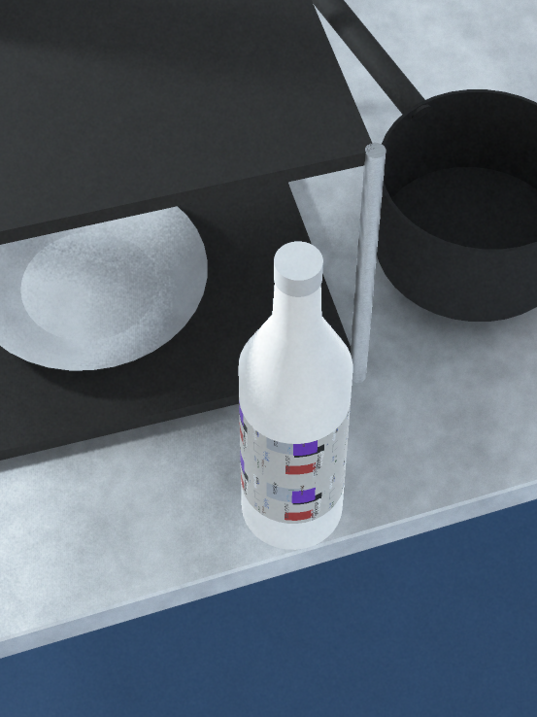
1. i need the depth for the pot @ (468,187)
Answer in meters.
1.445 m.
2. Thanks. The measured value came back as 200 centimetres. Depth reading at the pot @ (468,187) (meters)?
2 m.
